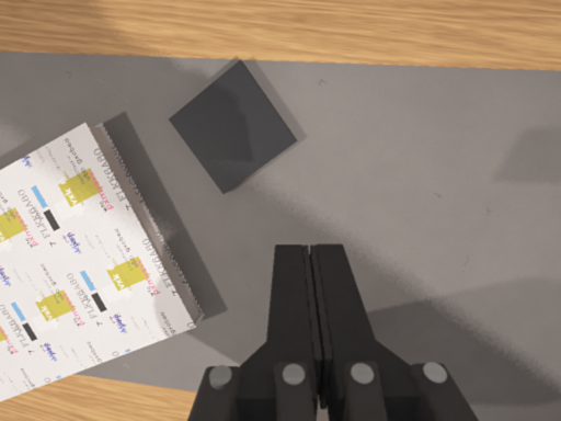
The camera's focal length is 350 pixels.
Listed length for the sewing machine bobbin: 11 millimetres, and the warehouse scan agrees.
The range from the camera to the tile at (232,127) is 190 millimetres.
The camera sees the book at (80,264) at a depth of 208 millimetres.
